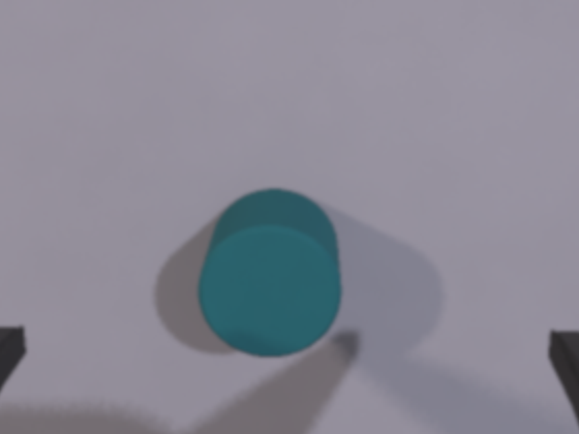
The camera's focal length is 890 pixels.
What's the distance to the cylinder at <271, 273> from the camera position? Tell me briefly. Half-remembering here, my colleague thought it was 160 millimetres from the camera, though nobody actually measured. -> Relative to the camera, the cylinder at <271, 273> sits at a depth of 197 millimetres.
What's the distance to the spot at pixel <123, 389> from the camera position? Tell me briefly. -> The distance between the lens and the spot at pixel <123, 389> is 241 millimetres.
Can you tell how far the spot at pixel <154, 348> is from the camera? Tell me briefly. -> In camera coordinates, the spot at pixel <154, 348> has a depth of 237 millimetres.
